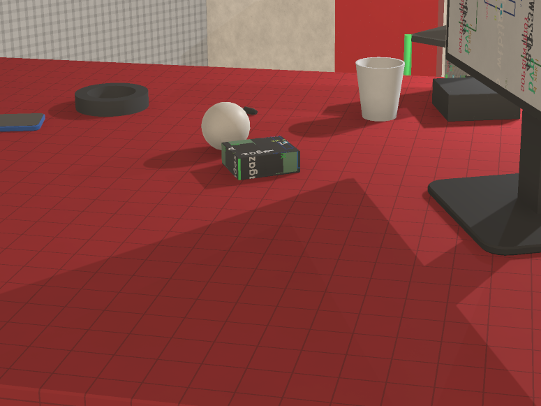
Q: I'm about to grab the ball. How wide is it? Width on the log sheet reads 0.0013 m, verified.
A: About 0.07 m, going by the photo. Is 0.0013 m a typo?
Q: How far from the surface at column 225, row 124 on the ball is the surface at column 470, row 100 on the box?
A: I'd say 0.39 m.
